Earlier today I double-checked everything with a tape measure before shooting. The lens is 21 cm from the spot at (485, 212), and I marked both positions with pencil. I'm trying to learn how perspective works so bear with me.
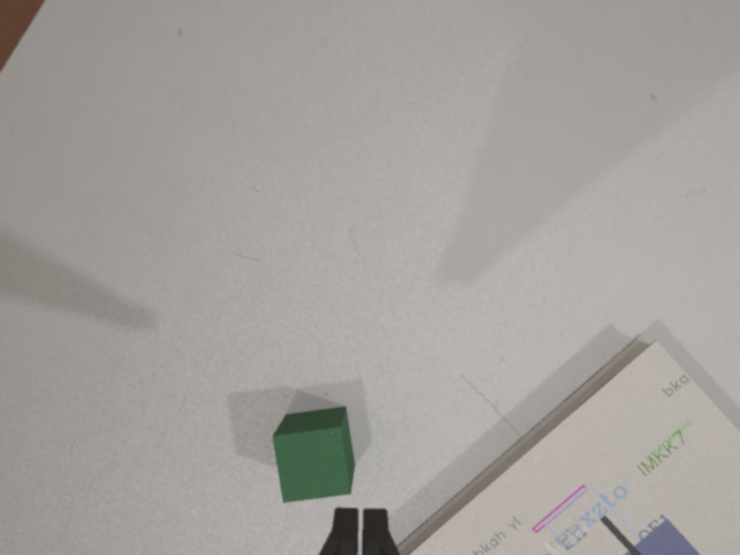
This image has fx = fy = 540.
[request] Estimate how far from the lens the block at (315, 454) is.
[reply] Approximately 19.3 cm
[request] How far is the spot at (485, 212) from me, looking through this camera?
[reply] 21 cm
